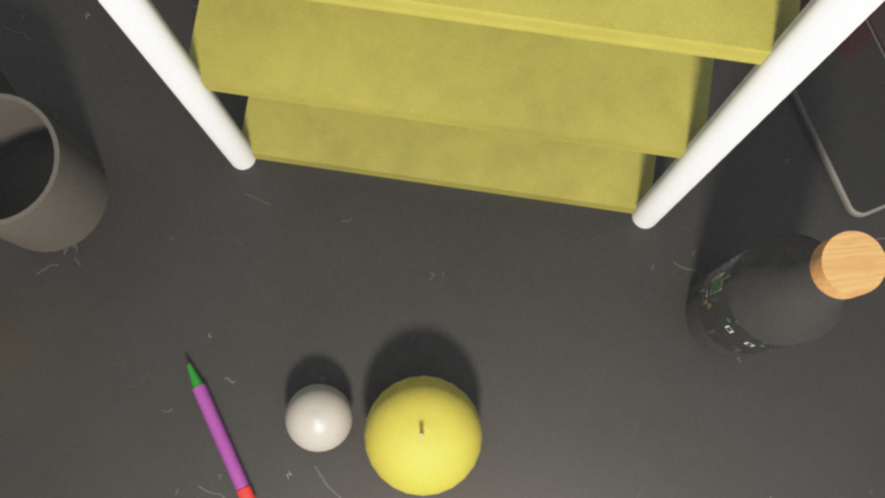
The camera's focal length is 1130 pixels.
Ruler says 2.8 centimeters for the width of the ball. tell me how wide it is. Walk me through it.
Real span ≈ 2.8 cm (from the question)
There's nothing to calculate: the width is 2.8 cm.
